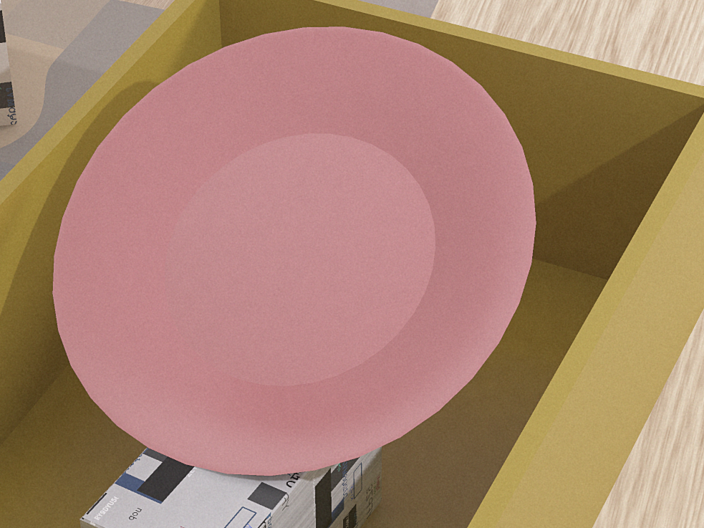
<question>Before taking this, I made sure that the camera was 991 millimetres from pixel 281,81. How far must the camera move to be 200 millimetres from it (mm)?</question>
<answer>It works out to 791 millimetres.</answer>
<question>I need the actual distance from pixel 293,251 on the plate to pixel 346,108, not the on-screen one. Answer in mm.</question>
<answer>I get 74 millimetres.</answer>
